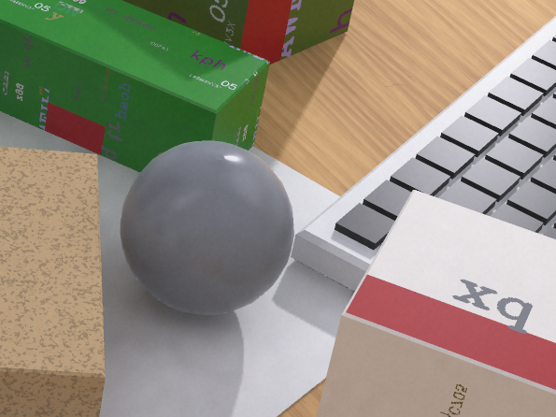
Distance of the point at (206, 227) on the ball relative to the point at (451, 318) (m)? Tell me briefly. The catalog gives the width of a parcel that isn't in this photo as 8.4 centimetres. Estimated: 0.1m.
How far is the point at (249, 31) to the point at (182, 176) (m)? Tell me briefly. Around 0.15m.
